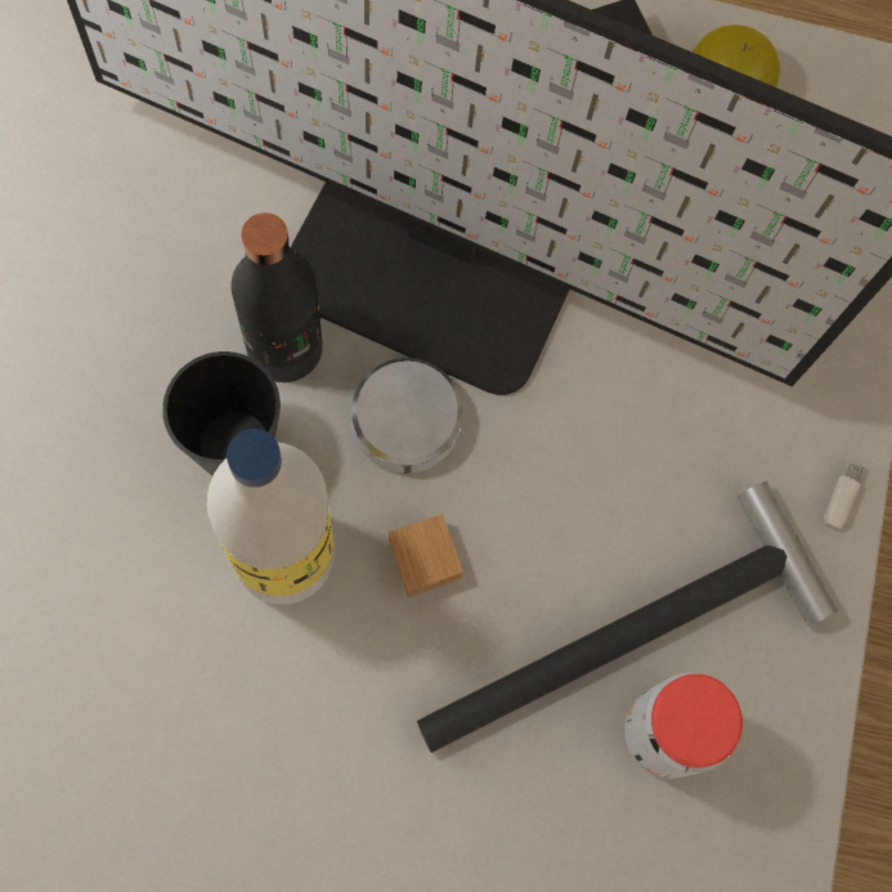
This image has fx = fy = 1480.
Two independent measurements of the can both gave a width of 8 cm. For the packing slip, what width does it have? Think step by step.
True size ≈ 8.0 cm (given)
So the width is 8.0 cm.
